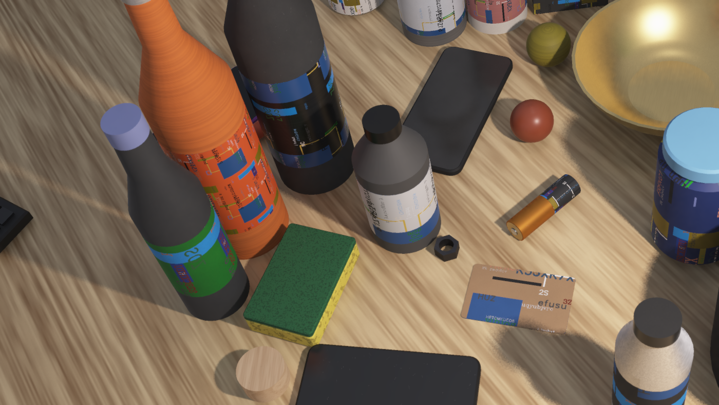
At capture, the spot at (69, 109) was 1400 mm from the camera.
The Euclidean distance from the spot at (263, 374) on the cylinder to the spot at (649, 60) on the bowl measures 635 mm.
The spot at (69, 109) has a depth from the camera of 1400 mm.
